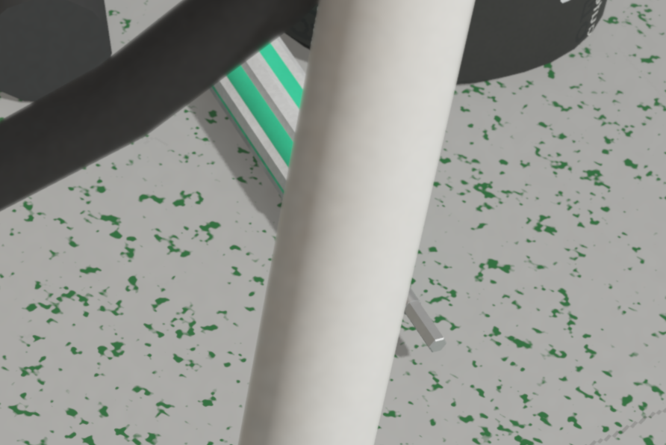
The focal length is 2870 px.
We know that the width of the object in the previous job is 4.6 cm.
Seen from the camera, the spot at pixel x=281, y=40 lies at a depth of 54.5 cm.
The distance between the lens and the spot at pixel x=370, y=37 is 22.7 cm.
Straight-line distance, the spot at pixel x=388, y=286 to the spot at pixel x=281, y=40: 30.2 cm.
